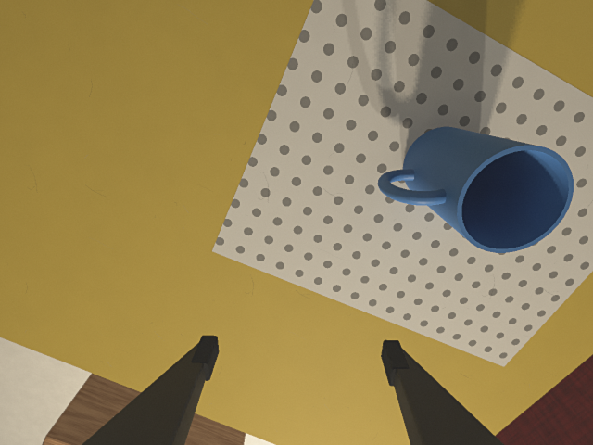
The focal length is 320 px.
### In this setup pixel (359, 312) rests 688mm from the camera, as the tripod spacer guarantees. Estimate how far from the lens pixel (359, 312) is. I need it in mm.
688mm.

